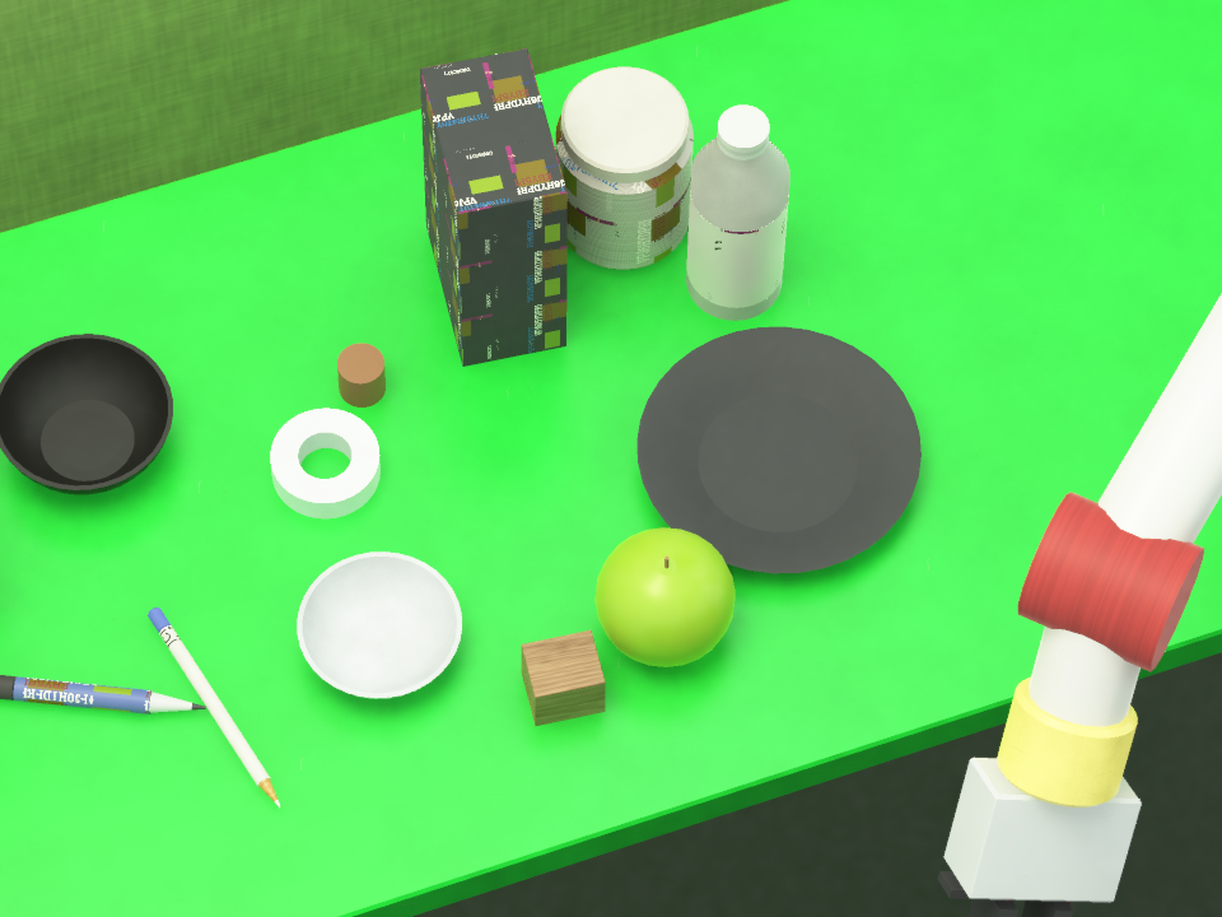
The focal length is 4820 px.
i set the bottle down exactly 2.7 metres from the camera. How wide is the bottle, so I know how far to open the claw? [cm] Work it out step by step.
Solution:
Depth ≈ 270.0 cm (your figure)
Edges: (690, 209), (786, 215)
Size in pixels = √((786 − 690)² + (215 − 209)²) = 96 px
Actual size = depth × size in pixels / focal length = 270.0 × 96 / 4820 = 5.4 cm
